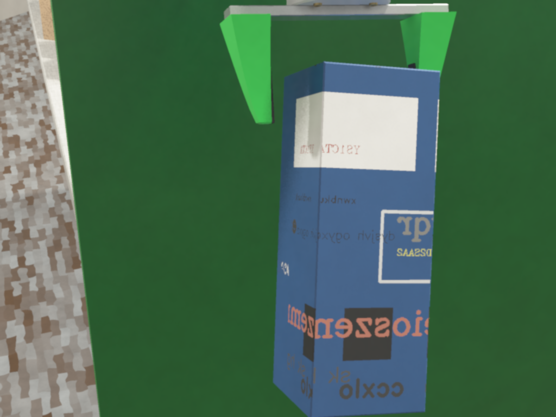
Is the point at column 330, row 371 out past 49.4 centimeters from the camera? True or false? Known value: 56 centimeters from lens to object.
True
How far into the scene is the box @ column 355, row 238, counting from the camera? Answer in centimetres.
Approximately 56 centimeters
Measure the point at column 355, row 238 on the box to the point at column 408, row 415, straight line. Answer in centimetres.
Approximately 69 centimeters
